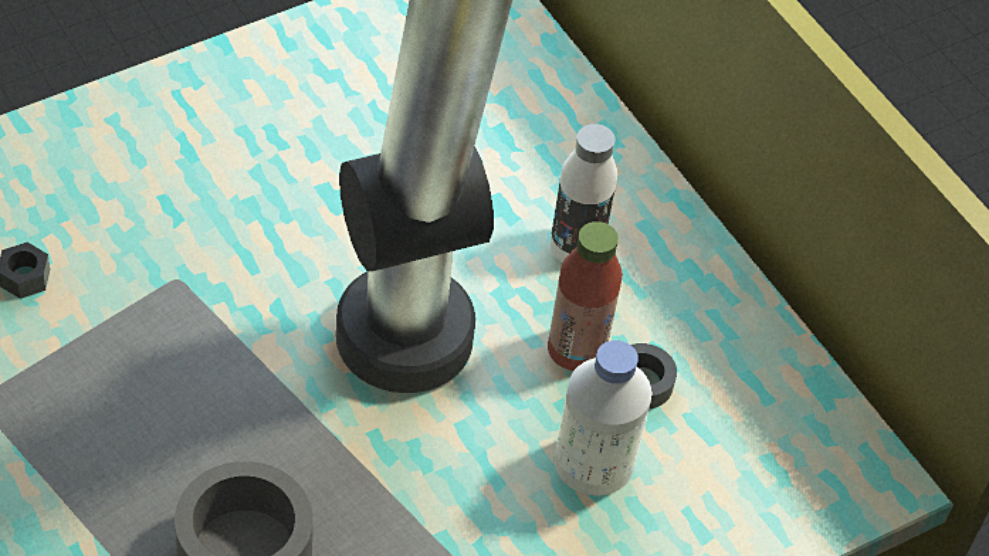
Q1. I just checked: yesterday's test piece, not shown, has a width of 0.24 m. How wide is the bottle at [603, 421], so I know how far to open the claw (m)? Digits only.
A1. 0.06

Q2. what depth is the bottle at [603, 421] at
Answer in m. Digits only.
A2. 1.57

